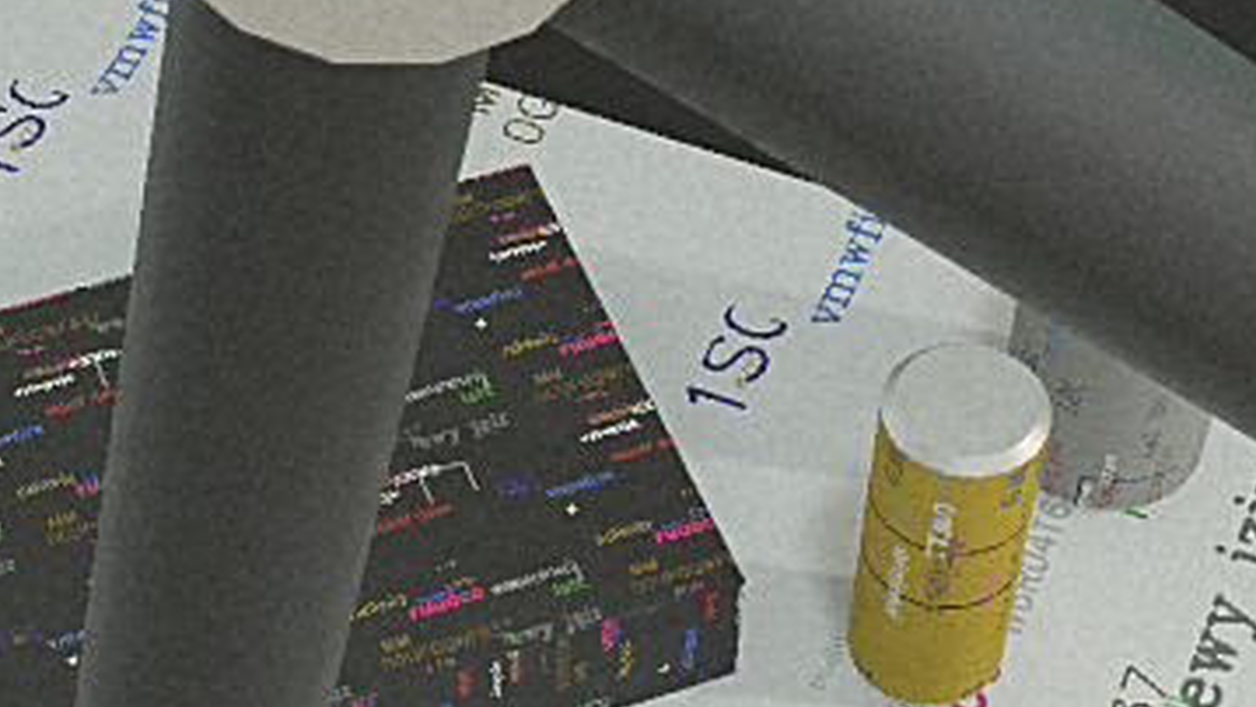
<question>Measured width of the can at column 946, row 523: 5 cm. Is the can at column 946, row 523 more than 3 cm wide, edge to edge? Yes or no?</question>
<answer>yes</answer>
